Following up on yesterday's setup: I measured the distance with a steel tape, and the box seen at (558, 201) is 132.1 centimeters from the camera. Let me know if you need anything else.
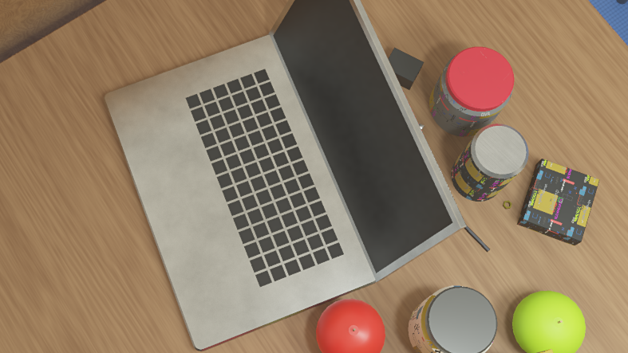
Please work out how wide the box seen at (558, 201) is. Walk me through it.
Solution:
Distance from the camera ≈ 132.1 cm (given)
Opposite edges: (526, 192), (590, 212)
Span in the image = √((590 − 526)² + (212 − 192)²) = 67 px
Focal length ≈ 930 px
True span = distance from the camera × span in the image / focal length = 132.1 × 67 / 930 = 9.5 cm
